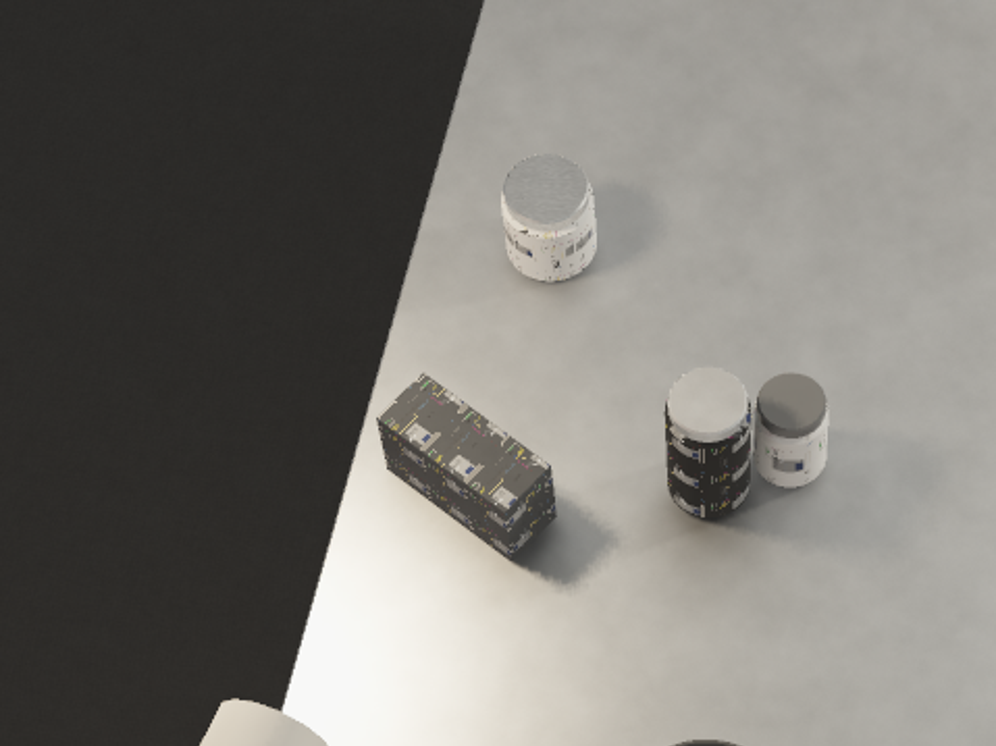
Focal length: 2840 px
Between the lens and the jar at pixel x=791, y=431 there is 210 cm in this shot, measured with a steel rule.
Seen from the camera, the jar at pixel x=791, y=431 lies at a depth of 210 cm.
